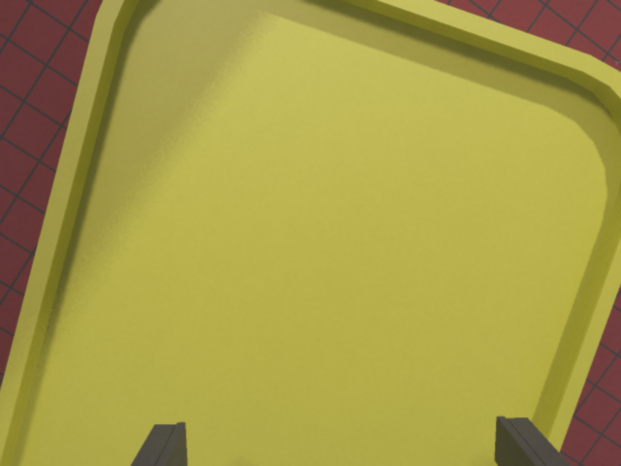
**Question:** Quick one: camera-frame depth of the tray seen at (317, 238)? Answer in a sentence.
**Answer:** The depth at the tray seen at (317, 238) is 6.4 inches.

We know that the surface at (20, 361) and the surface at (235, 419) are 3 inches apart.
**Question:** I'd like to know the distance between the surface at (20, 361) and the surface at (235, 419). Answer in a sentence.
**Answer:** The Euclidean distance from the surface at (20, 361) to the surface at (235, 419) measures 3 inches.

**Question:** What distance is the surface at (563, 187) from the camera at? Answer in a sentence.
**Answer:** The surface at (563, 187) has a depth from the camera of 6.6 inches.

